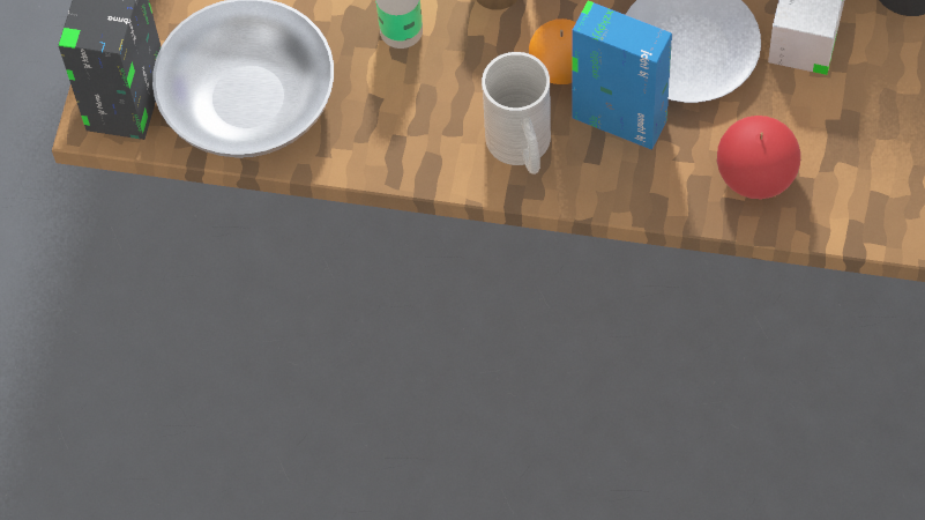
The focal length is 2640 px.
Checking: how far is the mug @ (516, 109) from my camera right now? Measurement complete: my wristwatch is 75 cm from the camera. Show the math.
True span ≈ 6.3 cm
Edges: (484, 114), (548, 112)
Span in pixels = √((548 − 484)² + (114 − 112)²) = 64 px
Depth = focal length × true span / span in pixels = 2640 × 6.3 / 64 = 259.9 cm
